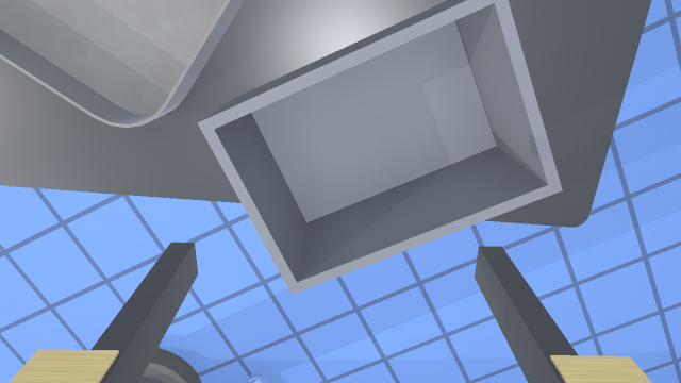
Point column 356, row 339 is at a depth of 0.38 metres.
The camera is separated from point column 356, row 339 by 0.38 metres.
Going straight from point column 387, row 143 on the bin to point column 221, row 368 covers 0.243 metres.
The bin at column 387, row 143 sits 0.319 metres from the camera.
